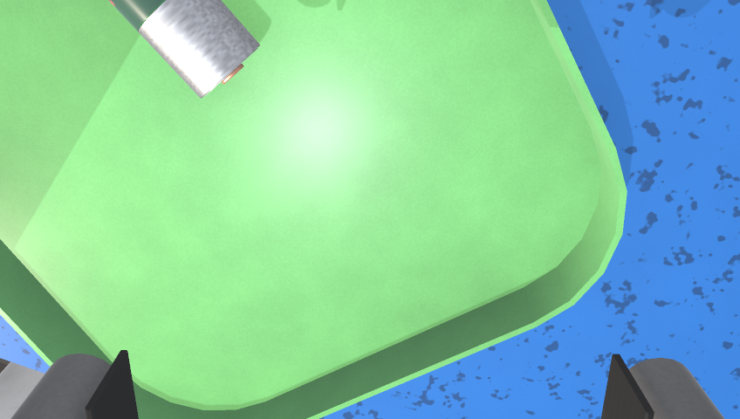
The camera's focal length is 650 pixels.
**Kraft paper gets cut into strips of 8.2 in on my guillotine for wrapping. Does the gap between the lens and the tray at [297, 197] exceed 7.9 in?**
yes

